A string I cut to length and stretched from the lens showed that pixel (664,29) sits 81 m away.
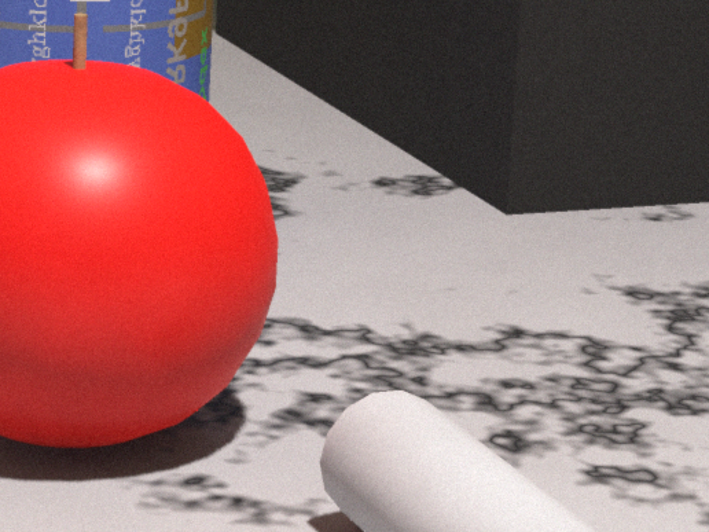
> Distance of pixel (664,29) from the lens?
That 81 m doesn't fit this picture. I'd estimate 81cm.
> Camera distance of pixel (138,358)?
roughly 60.1cm
